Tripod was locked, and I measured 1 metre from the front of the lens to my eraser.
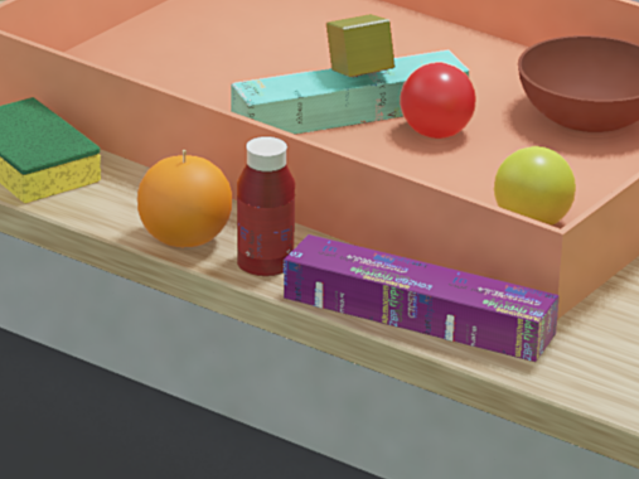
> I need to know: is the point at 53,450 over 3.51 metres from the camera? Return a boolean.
False
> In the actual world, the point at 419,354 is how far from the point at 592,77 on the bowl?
0.47 metres.
